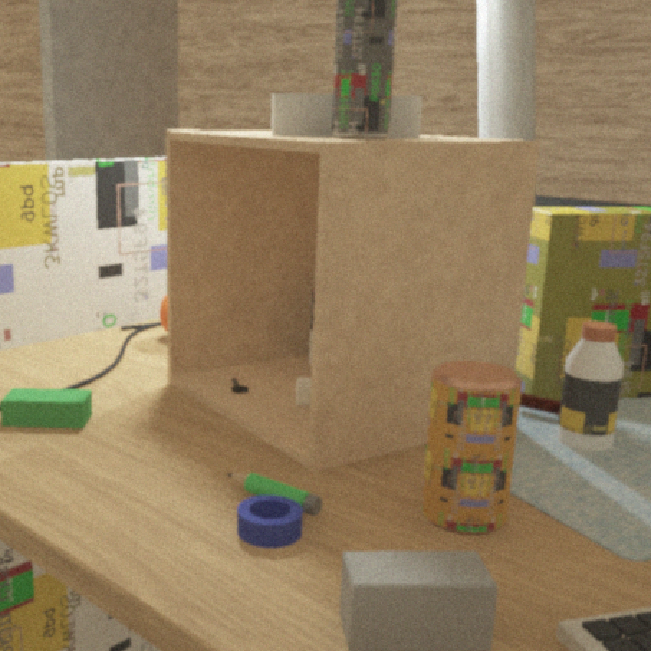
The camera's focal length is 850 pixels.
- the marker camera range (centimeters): 68.9
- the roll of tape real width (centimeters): 4.8
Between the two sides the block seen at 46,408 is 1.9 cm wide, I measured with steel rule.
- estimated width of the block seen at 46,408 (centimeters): 1.9
